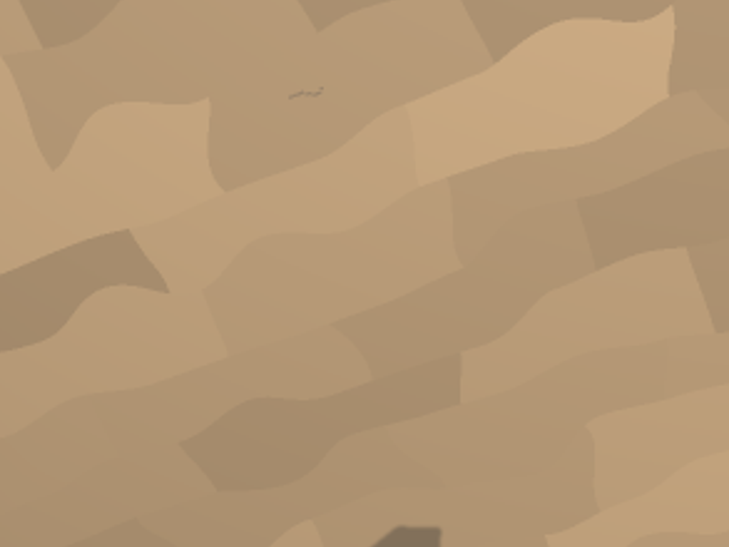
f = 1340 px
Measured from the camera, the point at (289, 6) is 17.6 cm away.
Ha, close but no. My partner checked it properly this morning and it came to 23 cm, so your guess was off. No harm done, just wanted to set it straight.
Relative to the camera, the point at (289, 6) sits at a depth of 23 cm.
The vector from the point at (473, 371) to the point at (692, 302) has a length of 4.4 cm.
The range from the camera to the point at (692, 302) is 25.7 cm.
